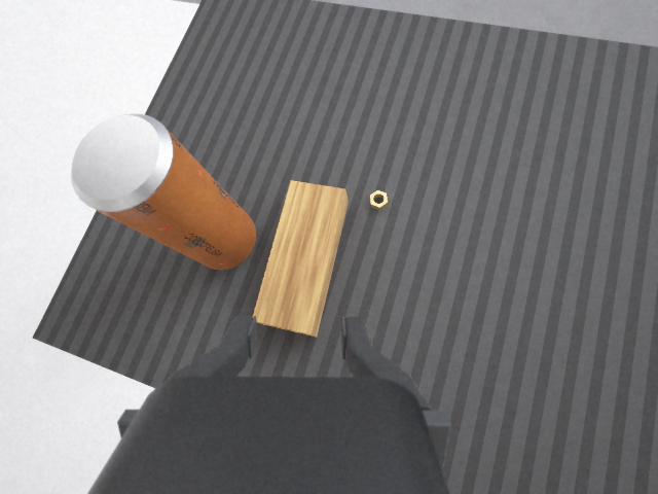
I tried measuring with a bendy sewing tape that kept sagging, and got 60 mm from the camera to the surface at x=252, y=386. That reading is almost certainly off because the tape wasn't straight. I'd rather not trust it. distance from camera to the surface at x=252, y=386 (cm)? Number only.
9.3
